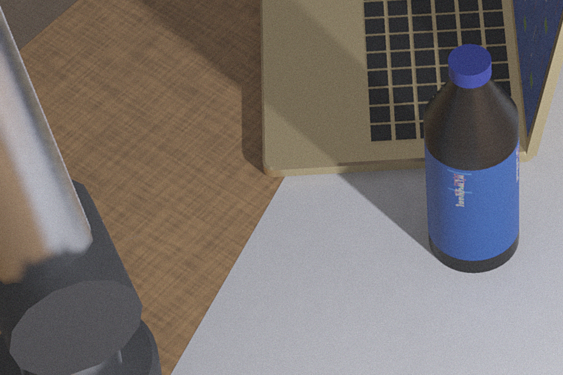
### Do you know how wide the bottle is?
0.07 m

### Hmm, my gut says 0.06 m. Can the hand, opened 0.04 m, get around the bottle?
No

